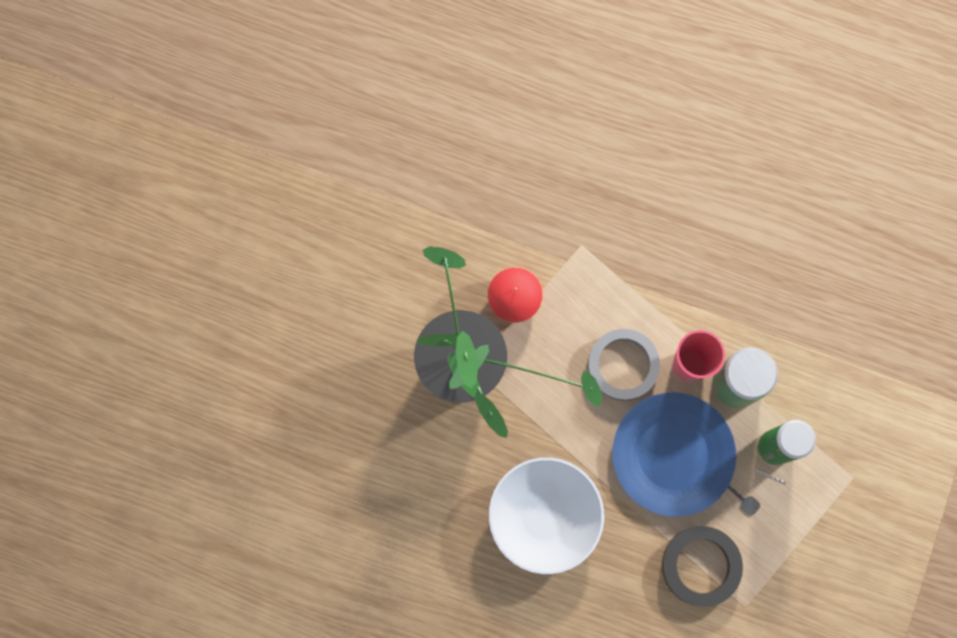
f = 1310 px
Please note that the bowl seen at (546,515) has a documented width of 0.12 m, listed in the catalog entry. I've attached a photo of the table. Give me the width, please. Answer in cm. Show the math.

Real span = 12.0 cm, as given
There's nothing to calculate: the width is 12.0 cm.
